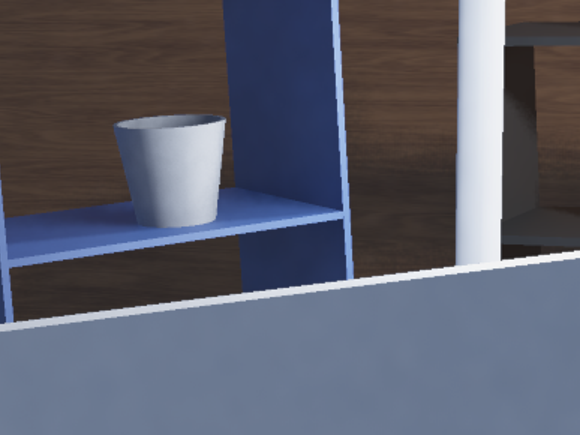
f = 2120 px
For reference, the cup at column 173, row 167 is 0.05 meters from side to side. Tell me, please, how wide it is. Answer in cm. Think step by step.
Physical span ≈ 5.0 cm, as given
There's nothing to calculate: the width is 5.0 cm.
